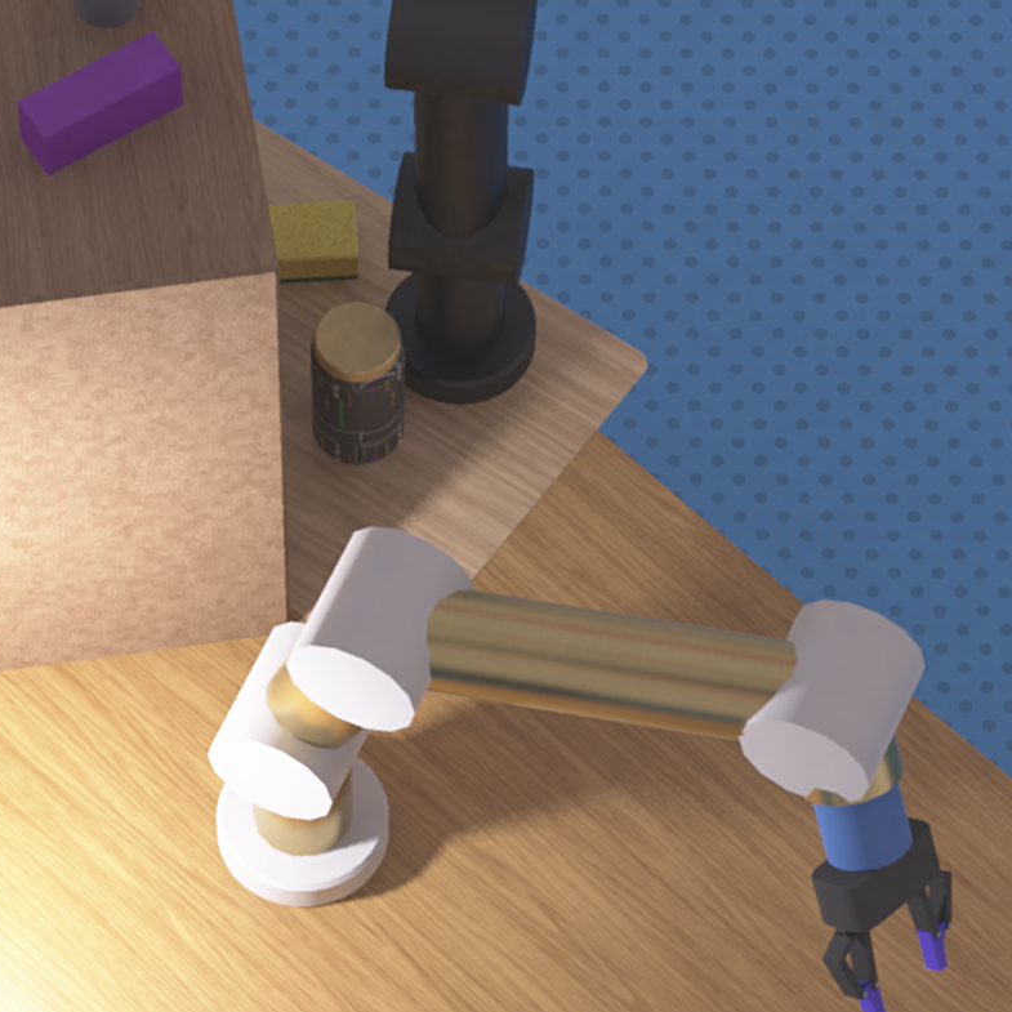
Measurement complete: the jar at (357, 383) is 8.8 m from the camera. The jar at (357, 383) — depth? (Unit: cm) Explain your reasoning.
Distance = 880.0 cm (your figure)
Answer: 880.0 cm
